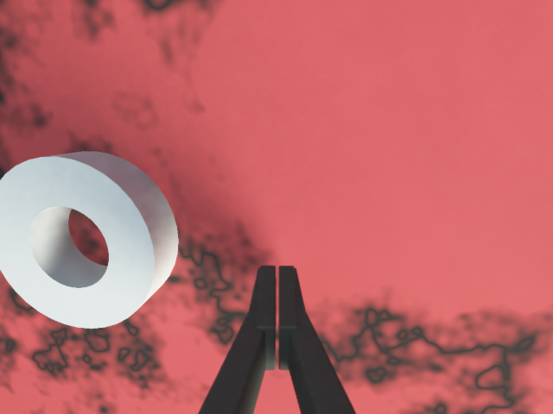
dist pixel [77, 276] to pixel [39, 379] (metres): 0.081
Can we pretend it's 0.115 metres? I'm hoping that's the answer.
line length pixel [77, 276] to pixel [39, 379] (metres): 0.081
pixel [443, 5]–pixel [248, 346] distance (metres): 0.115
